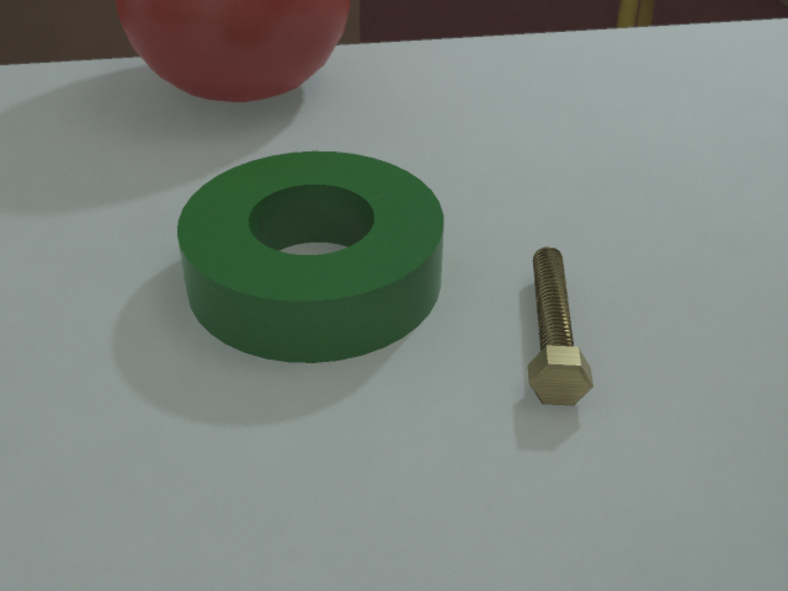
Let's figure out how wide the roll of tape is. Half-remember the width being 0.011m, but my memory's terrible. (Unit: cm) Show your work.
Distance: about 22.7 cm
Opposite edges: (181, 257), (441, 257)
Size in pixels = 441 - 181 = 260 px
Focal length: about 940 px
Physical size = distance * size in pixels / focal length = 22.7 * 260 / 940 = 6.3 cm
